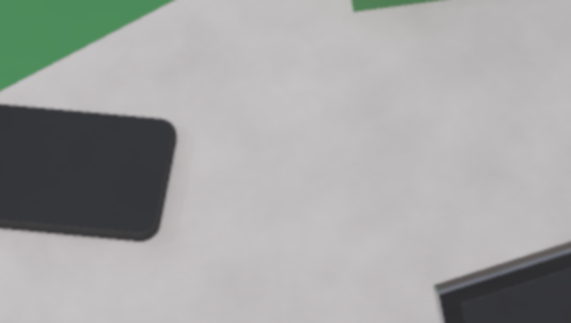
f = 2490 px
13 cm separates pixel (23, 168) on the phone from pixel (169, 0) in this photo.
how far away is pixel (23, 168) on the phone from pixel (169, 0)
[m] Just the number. 0.13
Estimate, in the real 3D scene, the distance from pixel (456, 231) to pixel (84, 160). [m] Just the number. 0.19
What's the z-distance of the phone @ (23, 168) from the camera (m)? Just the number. 1.26
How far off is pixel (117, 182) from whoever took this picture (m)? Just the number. 1.26
